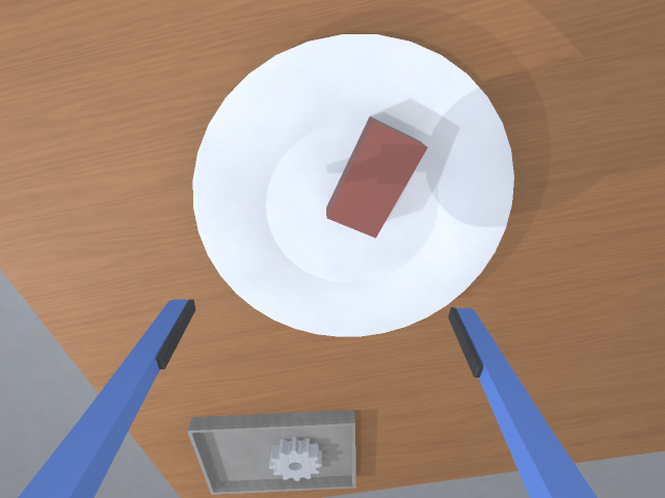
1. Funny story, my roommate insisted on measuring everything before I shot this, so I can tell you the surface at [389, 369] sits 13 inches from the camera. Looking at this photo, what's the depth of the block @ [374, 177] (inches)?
8 inches
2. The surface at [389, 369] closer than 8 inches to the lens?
Nope
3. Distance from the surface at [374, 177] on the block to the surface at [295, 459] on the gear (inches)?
12 inches
